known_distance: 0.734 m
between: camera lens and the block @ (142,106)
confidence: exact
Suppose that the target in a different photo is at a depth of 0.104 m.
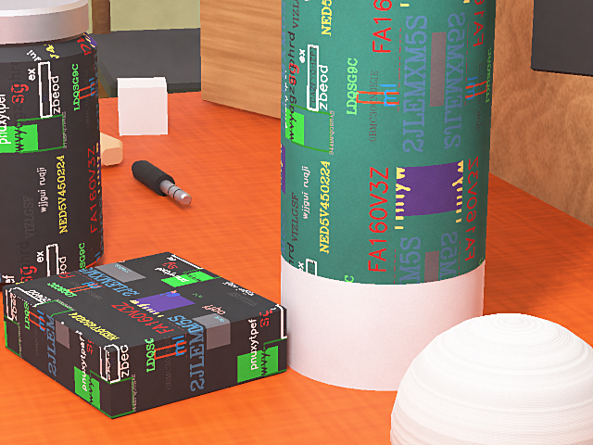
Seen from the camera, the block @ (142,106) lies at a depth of 0.734 m.
